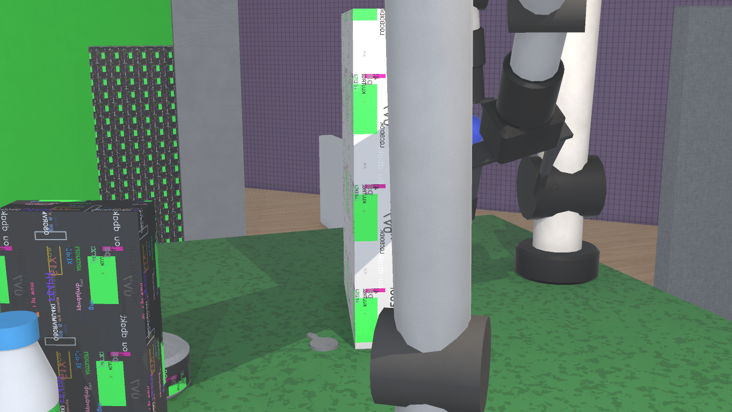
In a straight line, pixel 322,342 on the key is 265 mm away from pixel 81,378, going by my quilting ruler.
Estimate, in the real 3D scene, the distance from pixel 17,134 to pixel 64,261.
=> Around 3505 mm.
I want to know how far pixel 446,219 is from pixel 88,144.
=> Around 4028 mm.
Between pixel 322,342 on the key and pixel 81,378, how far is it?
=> 265 mm.
